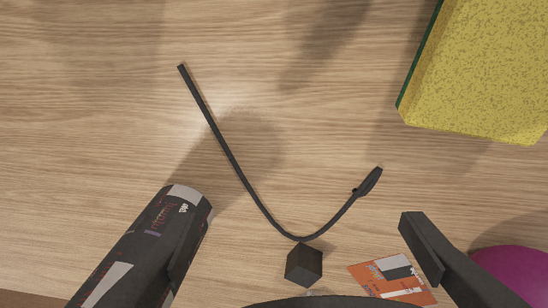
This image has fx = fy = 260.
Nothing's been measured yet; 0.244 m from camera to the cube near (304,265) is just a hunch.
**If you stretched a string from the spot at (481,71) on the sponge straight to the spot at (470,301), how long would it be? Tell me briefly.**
0.095 m

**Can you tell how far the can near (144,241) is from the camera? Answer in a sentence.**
I'd say 0.167 m.

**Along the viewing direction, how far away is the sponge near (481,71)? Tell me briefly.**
Estimated at 0.115 m.

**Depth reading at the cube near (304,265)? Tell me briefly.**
Looks like 0.218 m.

